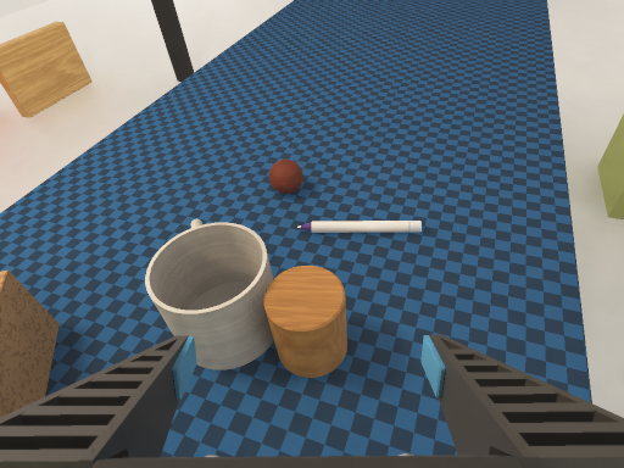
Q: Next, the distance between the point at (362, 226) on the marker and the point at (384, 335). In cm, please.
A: The distance is about 12 cm.
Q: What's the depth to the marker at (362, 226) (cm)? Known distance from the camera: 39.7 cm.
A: That's 39.7 cm.
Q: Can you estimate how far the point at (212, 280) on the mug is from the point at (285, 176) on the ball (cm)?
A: Straight line: 14.5 cm.
